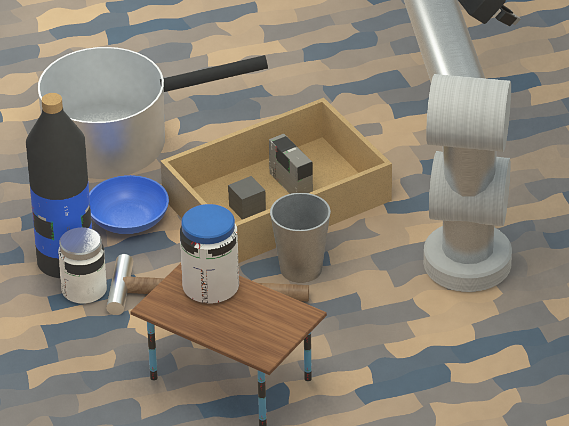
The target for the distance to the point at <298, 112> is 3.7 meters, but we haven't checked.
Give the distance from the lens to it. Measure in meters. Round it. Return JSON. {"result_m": 4.6}
